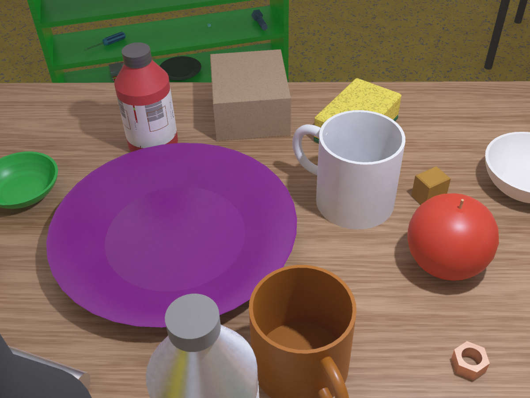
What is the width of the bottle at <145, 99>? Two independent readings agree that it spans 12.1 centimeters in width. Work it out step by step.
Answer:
True span ≈ 12.1 cm (given)
No estimate is needed, so the answer is 12.1 cm.
